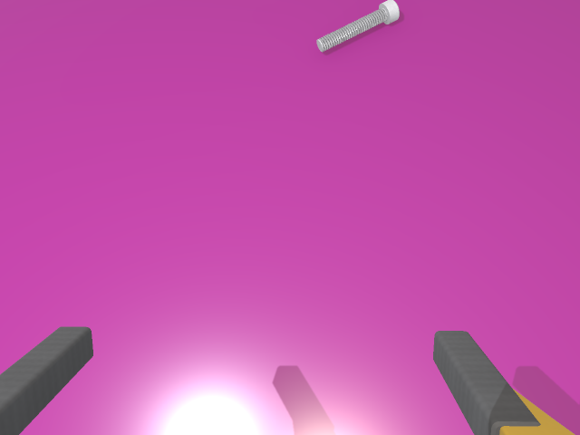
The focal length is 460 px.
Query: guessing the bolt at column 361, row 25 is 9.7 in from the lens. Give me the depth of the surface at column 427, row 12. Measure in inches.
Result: 10.8 in
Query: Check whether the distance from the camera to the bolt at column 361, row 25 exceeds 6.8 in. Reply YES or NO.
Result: YES
